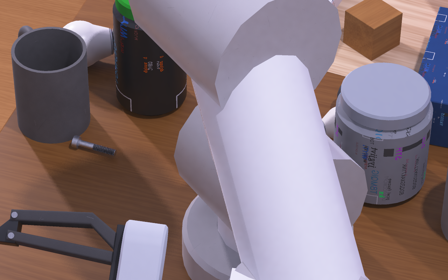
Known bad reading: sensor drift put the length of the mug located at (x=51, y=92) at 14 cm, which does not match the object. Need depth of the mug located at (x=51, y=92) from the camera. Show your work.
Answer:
Physical size ≈ 10.4 cm
Opposite edges: (47, 27), (54, 143)
Apparent size = √((54 − 47)² + (143 − 27)²) = 116 px
Focal length ≈ 1680 px
Depth = focal length × physical size / apparent size = 1680 × 10.4 / 116 = 150.6 cm
